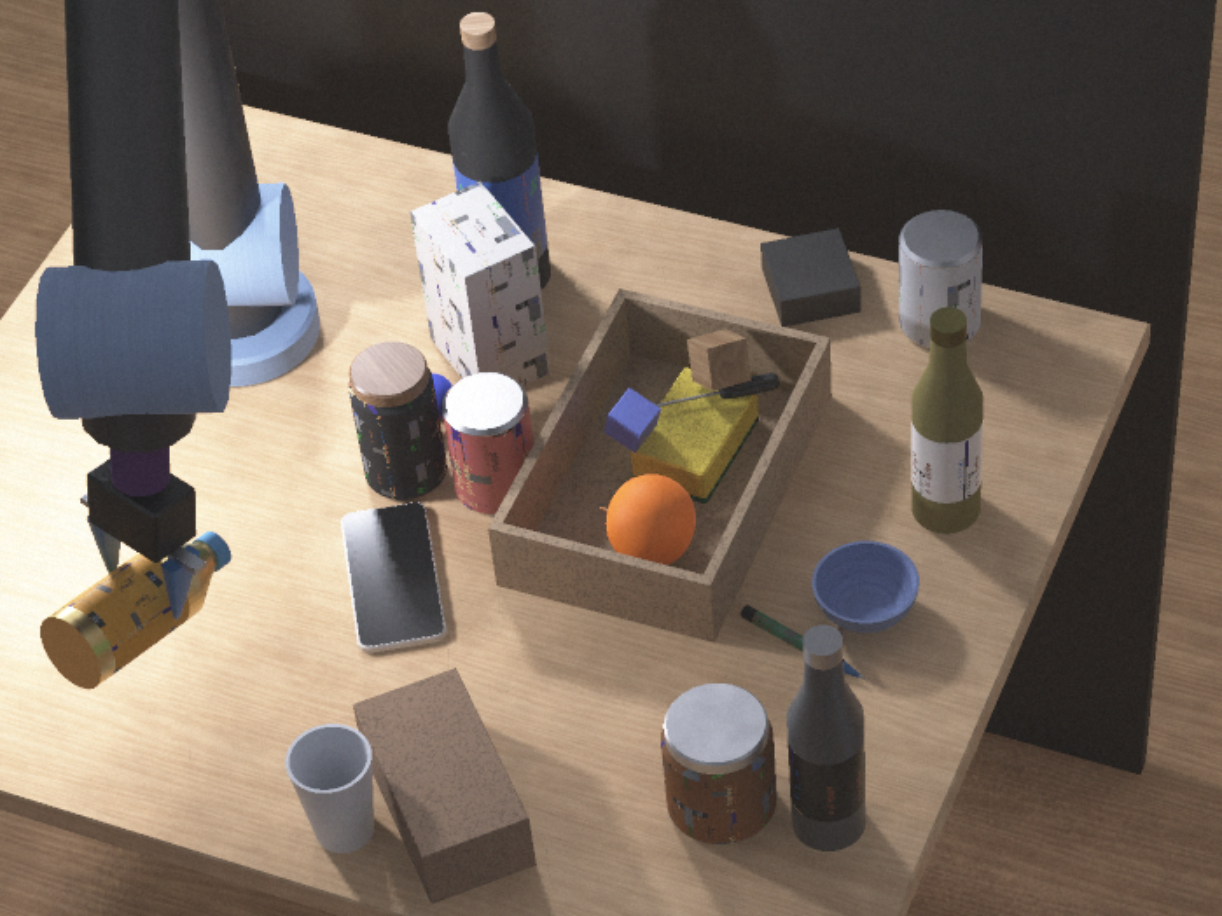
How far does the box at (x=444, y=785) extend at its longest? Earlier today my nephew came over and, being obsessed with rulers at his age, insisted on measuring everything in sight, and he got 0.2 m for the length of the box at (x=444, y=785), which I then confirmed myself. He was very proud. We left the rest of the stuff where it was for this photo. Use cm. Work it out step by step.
True size = 20.0 cm, as given
So the length is 20.0 cm.
